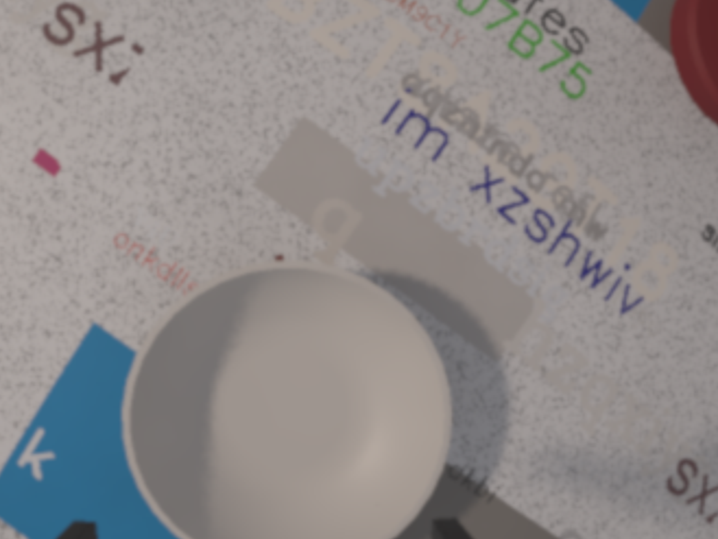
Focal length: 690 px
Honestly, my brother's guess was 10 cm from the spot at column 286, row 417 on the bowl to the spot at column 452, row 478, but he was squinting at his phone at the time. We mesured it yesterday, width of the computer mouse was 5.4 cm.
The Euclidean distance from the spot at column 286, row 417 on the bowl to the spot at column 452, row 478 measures 8.4 cm.
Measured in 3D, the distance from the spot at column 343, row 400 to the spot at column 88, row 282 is 12.3 cm.
